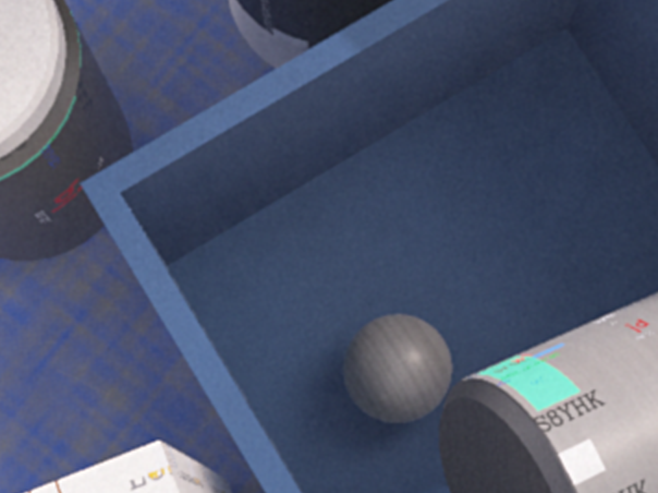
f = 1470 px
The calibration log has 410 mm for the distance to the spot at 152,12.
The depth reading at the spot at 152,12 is 410 mm.
